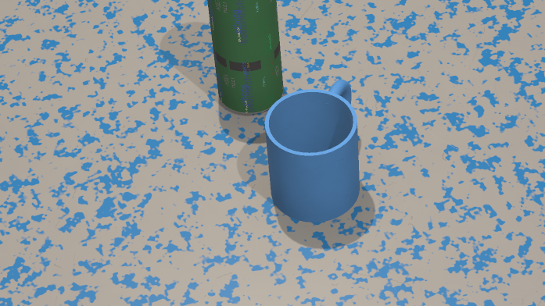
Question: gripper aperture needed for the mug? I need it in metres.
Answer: It measures about 0.07 meters.

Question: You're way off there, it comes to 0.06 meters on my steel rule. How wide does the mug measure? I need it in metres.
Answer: No need to estimate: it's 0.06 meters.

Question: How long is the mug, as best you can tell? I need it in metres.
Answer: It's 0.09 meters long.

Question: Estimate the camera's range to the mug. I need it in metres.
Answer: The camera is 1.22 meters from the mug.

